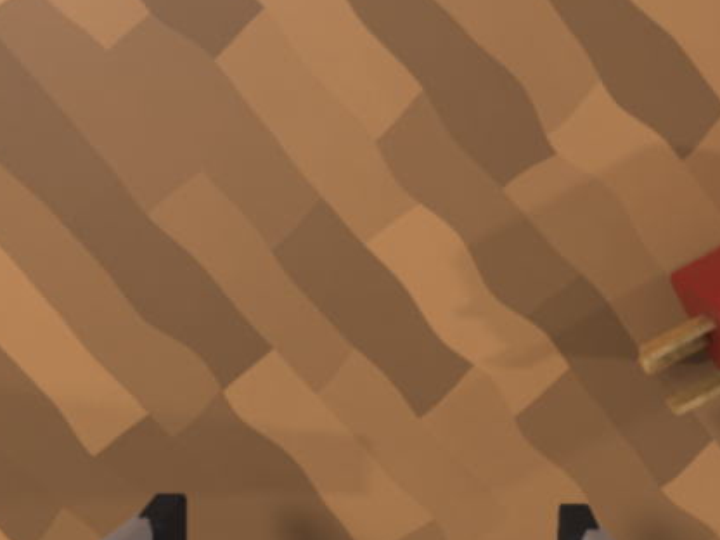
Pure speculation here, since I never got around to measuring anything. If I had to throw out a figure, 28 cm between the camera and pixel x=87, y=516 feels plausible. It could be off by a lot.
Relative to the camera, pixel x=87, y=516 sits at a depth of 19.9 cm.
